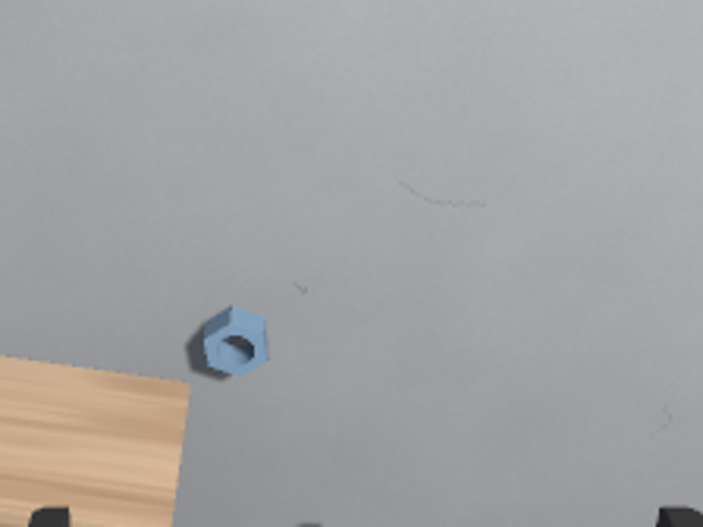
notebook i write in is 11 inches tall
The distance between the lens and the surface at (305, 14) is 6 inches.
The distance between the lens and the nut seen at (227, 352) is 8 inches.
